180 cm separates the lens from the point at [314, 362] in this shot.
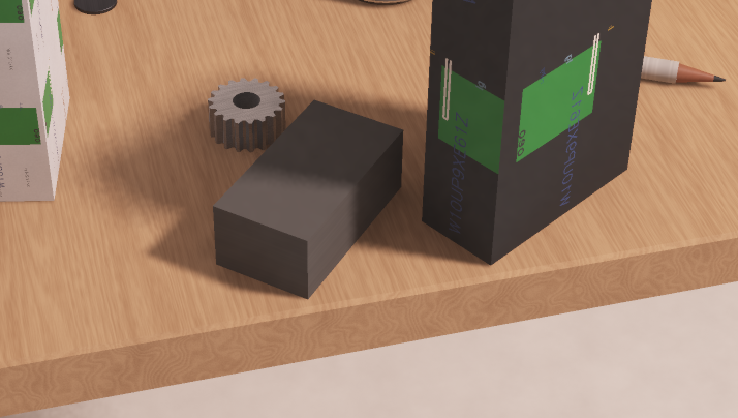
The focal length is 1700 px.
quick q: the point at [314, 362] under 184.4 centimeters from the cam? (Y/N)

Y.

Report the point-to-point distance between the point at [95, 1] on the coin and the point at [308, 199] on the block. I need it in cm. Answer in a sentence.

It comes to 20.9 centimeters.

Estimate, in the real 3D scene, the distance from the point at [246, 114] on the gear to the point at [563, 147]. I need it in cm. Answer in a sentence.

It comes to 14 centimeters.

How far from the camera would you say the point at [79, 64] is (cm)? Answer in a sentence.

That's 77.3 centimeters.

